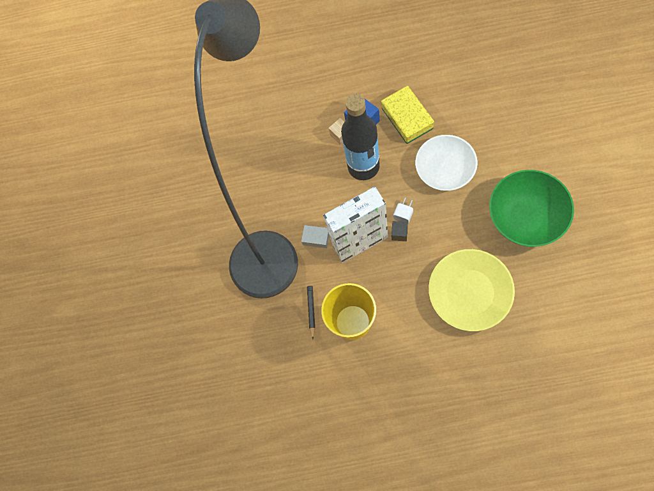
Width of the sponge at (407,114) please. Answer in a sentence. Width-wise, the sponge at (407,114) comes in at 6.6 cm.
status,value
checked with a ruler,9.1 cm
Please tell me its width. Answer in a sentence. The width of the sponge at (407,114) is 9.1 cm.
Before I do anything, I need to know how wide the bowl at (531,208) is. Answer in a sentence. The bowl at (531,208) measures 19.3 cm across.
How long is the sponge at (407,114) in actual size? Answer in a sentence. The longest visible dimension of the sponge at (407,114) is 13.4 cm.
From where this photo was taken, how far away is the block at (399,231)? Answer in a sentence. The block at (399,231) has a depth from the camera of 163.8 cm.
